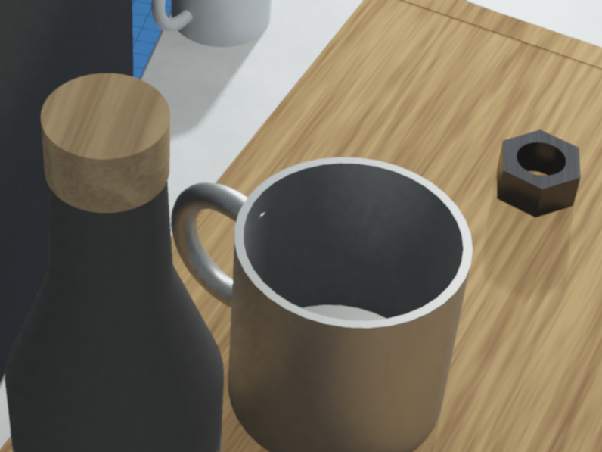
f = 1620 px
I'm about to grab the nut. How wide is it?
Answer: 3.4 cm.
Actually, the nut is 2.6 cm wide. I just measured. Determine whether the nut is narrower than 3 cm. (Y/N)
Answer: Y.
